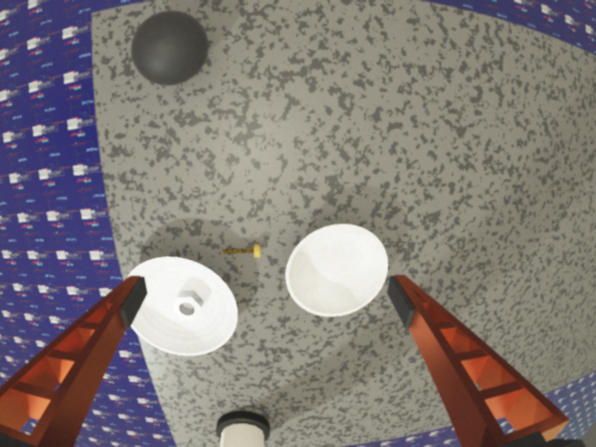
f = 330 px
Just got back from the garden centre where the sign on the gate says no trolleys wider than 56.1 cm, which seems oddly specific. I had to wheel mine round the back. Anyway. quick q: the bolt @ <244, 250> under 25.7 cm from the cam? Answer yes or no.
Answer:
No.
